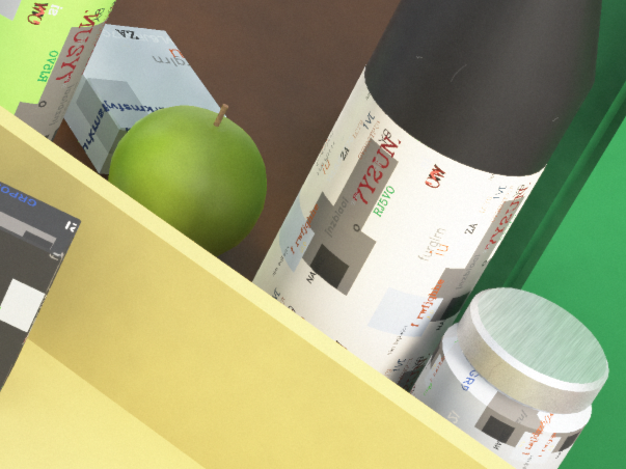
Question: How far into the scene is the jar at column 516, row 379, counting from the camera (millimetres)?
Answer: 746 millimetres

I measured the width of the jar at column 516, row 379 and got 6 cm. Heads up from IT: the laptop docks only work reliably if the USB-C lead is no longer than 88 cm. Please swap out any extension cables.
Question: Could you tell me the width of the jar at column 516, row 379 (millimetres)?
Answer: 60 millimetres

